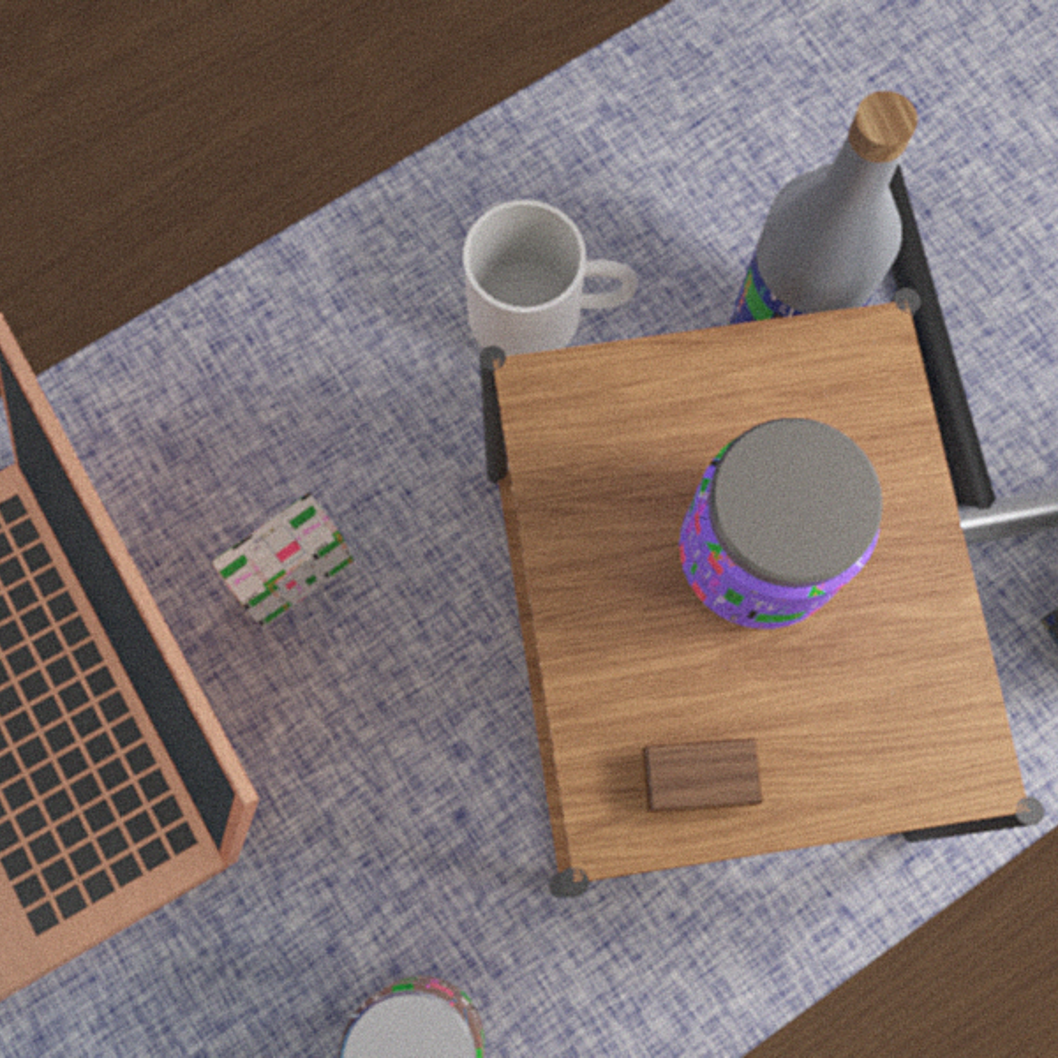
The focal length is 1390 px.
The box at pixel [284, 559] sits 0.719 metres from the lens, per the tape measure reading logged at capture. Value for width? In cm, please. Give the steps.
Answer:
Distance ≈ 71.9 cm, as given
Edge pixels: (237, 595), (332, 525)
Size in the image = √((332 − 237)² + (595 − 525)²) = 118 px
Physical size = distance × size in the image / focal length = 71.9 × 118 / 1390 = 6.1 cm
